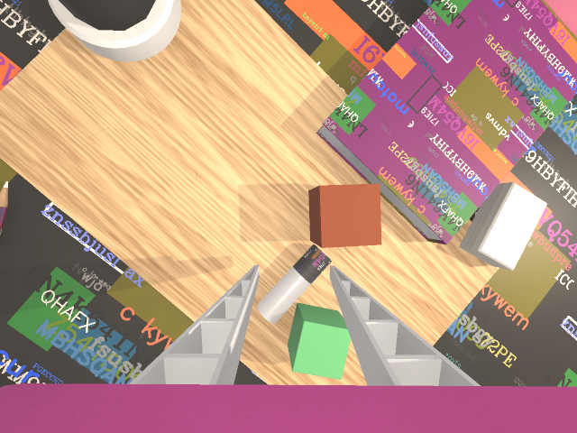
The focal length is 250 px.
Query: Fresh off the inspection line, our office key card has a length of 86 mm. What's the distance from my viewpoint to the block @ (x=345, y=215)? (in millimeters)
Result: 178
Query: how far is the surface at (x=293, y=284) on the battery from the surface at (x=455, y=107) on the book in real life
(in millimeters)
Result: 196
